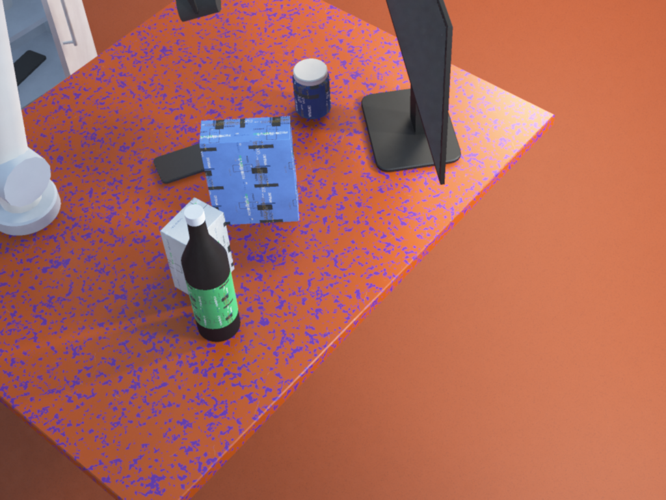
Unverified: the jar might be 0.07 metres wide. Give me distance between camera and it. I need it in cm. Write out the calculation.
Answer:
Actual size ≈ 7.2 cm
Edges: (293, 90), (329, 87)
Apparent size = √((329 - 293)² + (90 - 87)²) = 36 px
Focal length ≈ 1070 px
Depth = focal length · actual size / apparent size = 1070 · 7.2 / 36 = 214.0 cm
